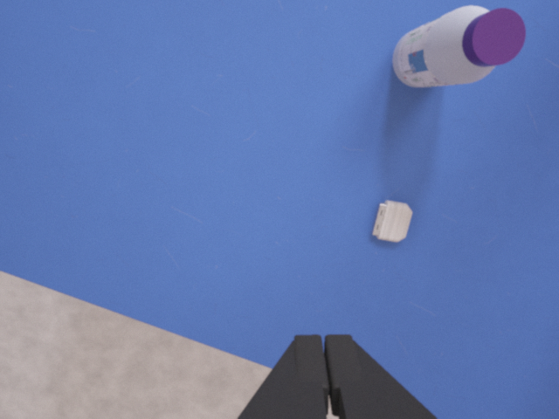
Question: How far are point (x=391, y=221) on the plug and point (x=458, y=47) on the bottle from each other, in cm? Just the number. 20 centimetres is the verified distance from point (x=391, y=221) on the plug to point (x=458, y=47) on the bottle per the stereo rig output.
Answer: 20

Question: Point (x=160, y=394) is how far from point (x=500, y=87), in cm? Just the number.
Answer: 145.7

